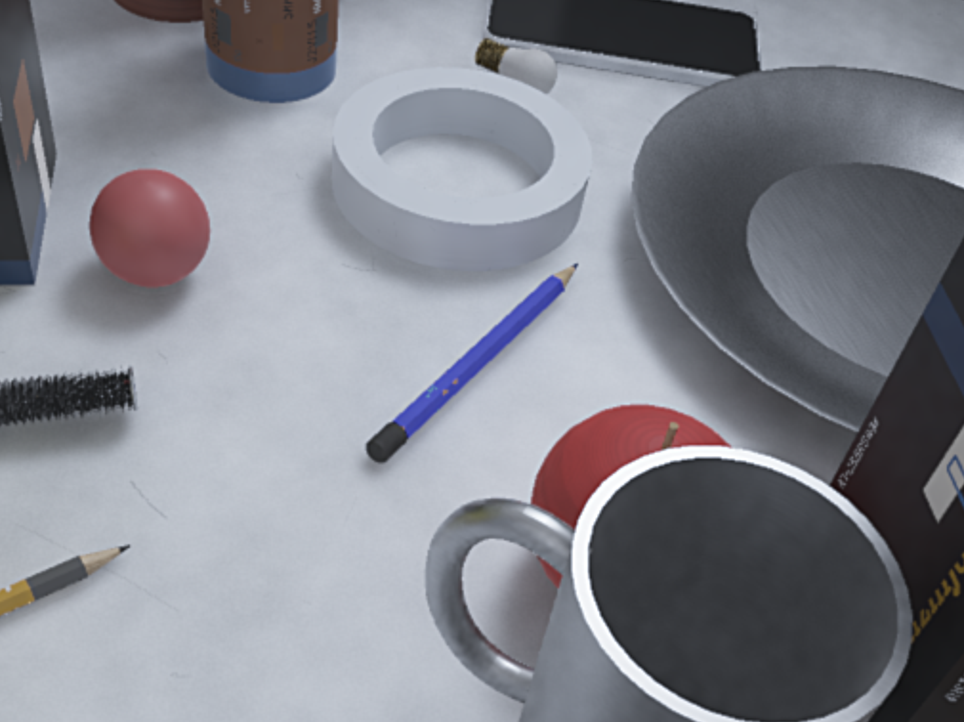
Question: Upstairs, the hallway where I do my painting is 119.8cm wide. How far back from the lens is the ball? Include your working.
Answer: True span ≈ 4.1 cm
Edges: (90, 227), (209, 227)
Apparent span = 209 − 90 = 119 px
Focal length ≈ 1190 px
Depth = focal length × true span / apparent span = 1190 × 4.1 / 119 = 41.0 cm
